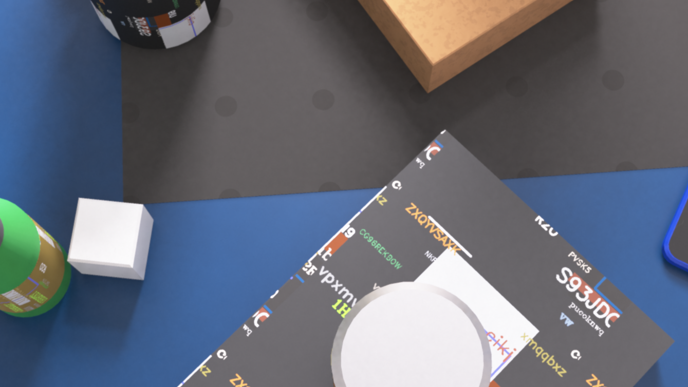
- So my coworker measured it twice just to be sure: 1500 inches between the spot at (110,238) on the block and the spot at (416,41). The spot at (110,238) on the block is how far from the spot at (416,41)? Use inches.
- It looks closer to 8 inches, so I'd double-check that 1500 inches.
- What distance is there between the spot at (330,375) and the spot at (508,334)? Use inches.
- approximately 4 inches
